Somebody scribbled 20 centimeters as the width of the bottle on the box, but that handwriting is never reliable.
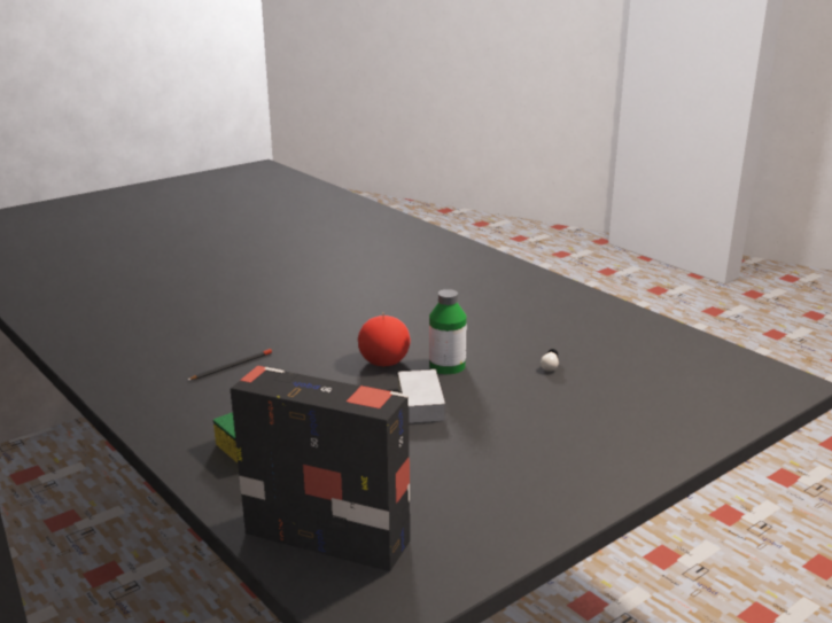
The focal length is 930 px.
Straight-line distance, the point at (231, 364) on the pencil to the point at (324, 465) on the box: 51.8 centimeters.
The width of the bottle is 5.5 centimeters.
